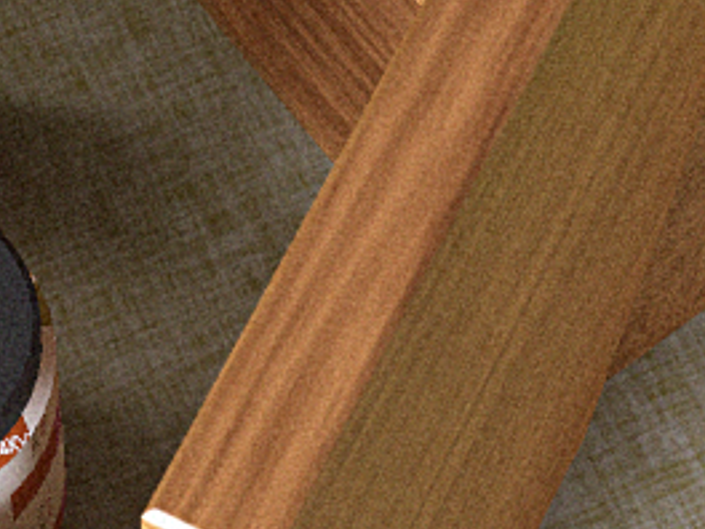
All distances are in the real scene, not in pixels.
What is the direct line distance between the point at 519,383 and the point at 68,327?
15.3 inches
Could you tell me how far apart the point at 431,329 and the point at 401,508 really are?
3.2 inches
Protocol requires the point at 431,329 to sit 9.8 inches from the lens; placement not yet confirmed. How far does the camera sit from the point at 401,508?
18.4 inches
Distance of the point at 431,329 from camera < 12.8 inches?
no
